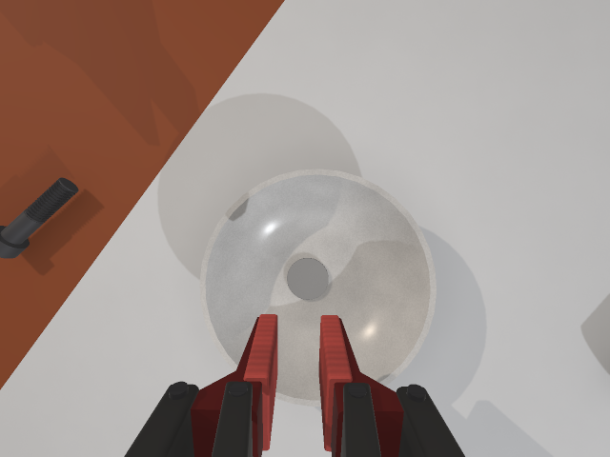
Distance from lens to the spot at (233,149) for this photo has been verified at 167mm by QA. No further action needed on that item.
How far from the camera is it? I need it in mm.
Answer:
167
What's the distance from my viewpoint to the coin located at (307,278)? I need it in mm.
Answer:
157
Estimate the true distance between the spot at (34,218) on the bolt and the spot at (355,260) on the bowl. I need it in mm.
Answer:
167
